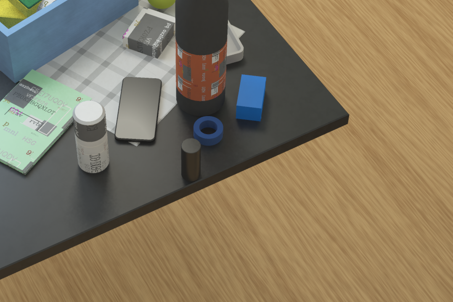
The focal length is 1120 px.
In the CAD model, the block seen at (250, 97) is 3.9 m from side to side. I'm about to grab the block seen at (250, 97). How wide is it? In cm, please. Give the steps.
3.9 m can't be right, so I'll go by the picture.
Distance ≈ 196.9 cm
Edge pixels: (238, 95), (263, 99)
Size in pixels = √((263 - 238)² + (99 - 95)²) = 25 px
True size = distance × size in pixels / focal length = 196.9 × 25 / 1120 = 4.4 cm
